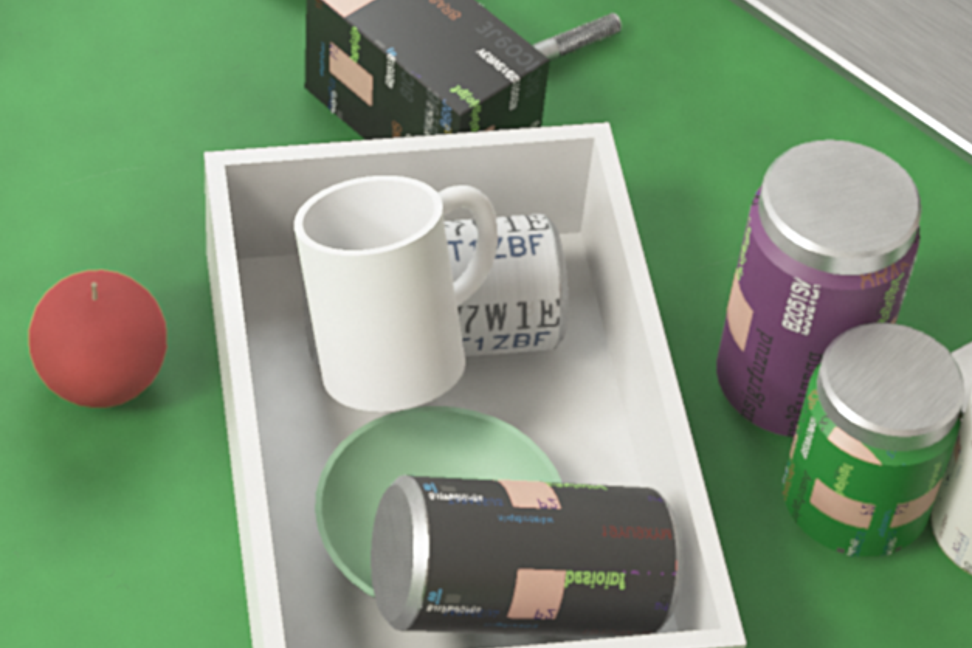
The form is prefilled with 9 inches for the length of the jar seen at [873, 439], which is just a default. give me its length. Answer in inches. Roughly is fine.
Approximately 4 inches.
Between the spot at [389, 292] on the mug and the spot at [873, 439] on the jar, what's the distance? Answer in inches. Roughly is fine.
~9 inches
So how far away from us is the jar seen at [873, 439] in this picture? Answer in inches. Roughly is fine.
The camera is 44 inches from the jar seen at [873, 439].
